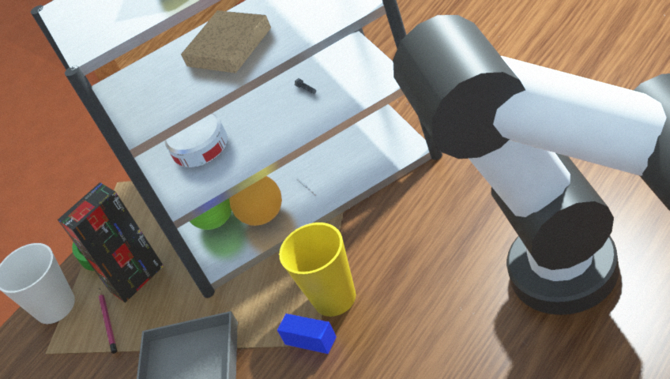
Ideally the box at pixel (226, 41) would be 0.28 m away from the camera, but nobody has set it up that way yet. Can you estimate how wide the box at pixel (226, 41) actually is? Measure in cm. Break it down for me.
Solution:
Distance ≈ 130.2 cm
Edge pixels: (204, 68), (249, 13)
Size in the image = √((249 − 204)² + (68 − 13)²) = 71 px
Focal length ≈ 980 px
Real size = distance × size in the image / focal length = 130.2 × 71 / 980 = 9.4 cm
